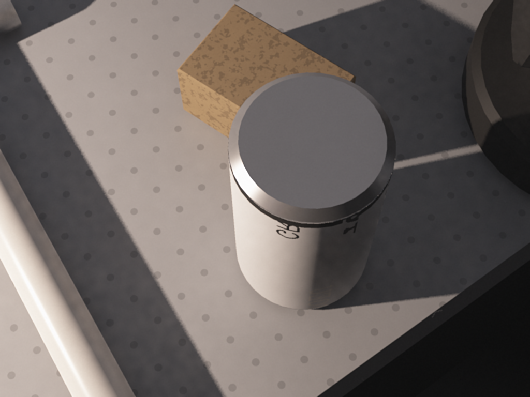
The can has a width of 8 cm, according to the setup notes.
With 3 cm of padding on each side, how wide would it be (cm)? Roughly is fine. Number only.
14
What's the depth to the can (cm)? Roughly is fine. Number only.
44
